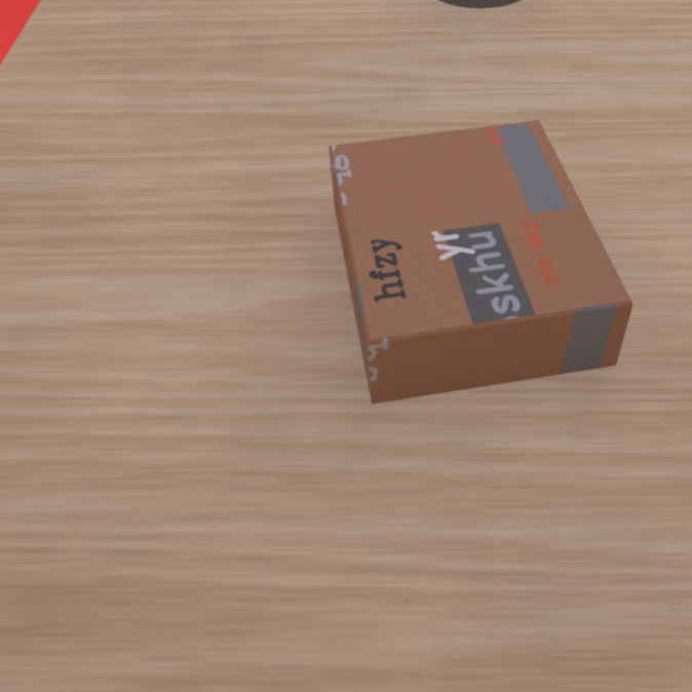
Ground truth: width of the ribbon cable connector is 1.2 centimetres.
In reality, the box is 7.4 centimetres wide.
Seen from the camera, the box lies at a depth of 23.5 centimetres.
